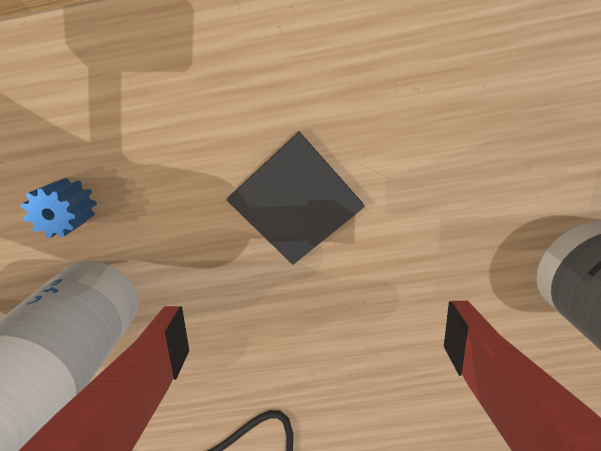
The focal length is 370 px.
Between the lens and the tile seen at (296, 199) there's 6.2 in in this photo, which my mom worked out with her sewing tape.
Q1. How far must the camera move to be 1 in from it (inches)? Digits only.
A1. 5.2

